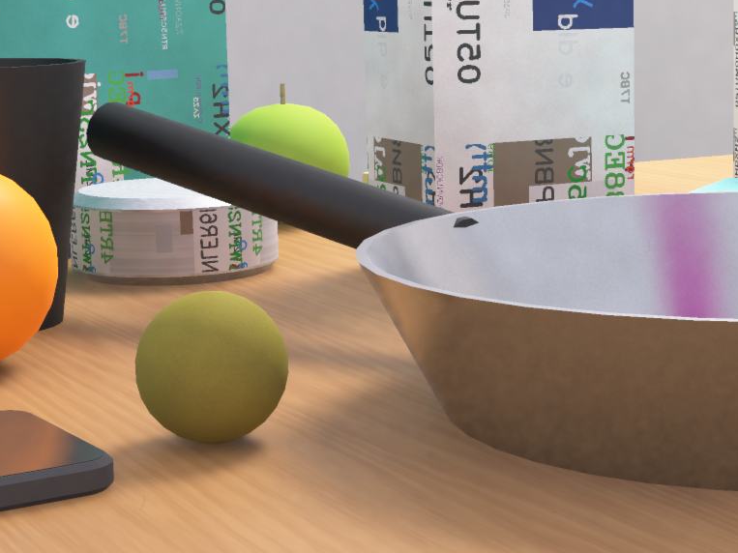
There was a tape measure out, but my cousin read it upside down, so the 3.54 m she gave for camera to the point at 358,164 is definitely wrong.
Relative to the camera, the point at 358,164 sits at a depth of 4.61 m.
